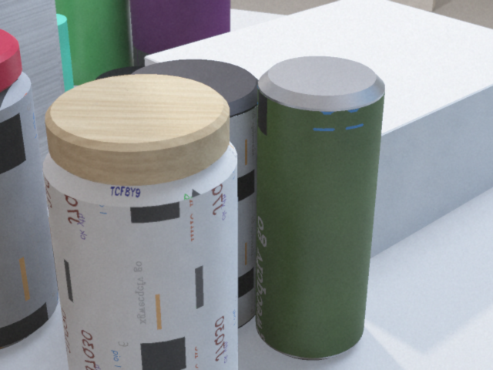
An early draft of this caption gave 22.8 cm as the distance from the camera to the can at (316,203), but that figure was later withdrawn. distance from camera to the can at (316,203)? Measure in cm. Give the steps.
Actual span ≈ 13.8 cm
Edge pixels: (310, 360), (322, 56)
Span in pixels = √((322 − 310)² + (360 − 56)²) = 304 px
Focal length ≈ 830 px
Depth = focal length × actual span ÷ span in pixels = 830 × 13.8 ÷ 304 = 37.7 cm
